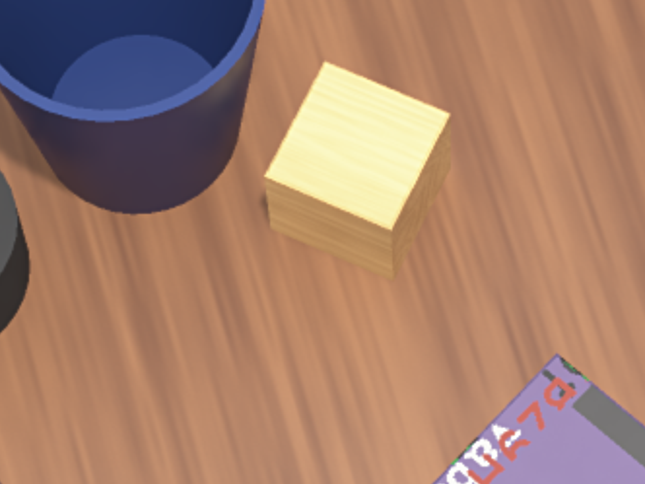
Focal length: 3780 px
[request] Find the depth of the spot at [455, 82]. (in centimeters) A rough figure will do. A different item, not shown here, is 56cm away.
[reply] 101cm
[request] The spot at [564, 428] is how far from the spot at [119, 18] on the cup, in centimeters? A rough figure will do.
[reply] 20cm
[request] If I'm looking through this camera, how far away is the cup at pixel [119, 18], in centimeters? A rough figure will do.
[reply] 101cm
